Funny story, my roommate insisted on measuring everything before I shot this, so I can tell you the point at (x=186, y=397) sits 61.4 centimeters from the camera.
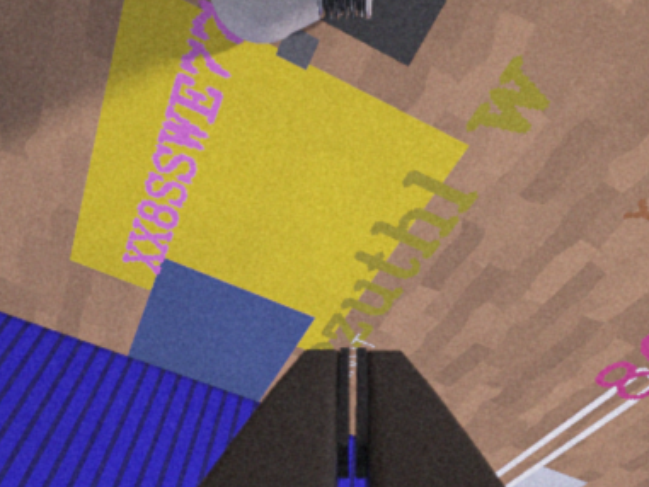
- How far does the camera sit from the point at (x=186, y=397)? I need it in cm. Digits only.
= 61.4
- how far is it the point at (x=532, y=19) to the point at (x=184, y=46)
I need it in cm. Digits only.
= 10.5
